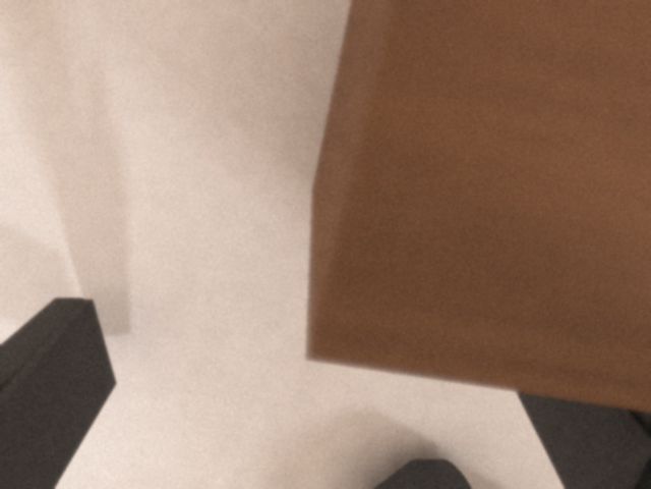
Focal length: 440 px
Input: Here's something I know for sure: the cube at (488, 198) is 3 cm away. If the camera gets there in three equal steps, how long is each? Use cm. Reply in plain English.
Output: It works out to 1 cm.
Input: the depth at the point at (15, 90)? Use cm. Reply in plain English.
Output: 7 cm from the camera.
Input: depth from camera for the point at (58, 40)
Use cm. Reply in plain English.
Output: That's 6 cm.
